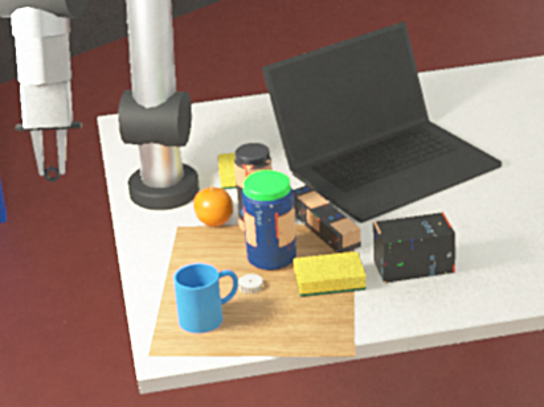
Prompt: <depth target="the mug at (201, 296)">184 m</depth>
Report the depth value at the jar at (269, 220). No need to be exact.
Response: 196 centimetres

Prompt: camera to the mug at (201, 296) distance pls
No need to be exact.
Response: 184 m can't be right. It looks like about 184 centimetres.

